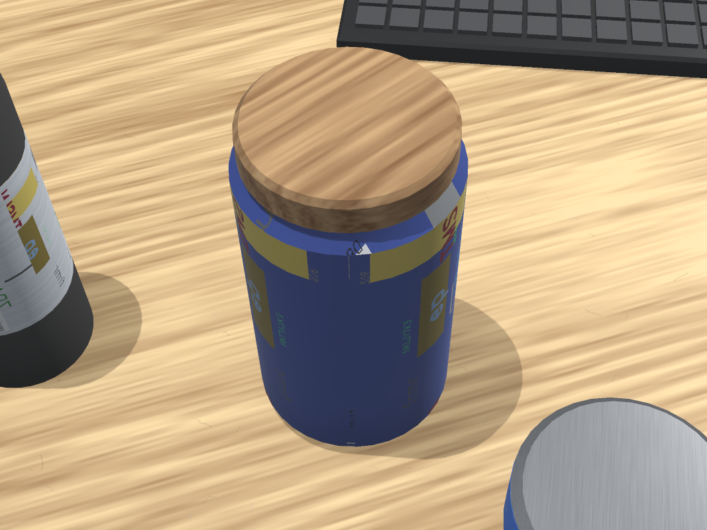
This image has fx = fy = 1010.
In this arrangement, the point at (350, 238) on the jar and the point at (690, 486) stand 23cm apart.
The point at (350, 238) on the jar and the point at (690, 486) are 23cm apart.
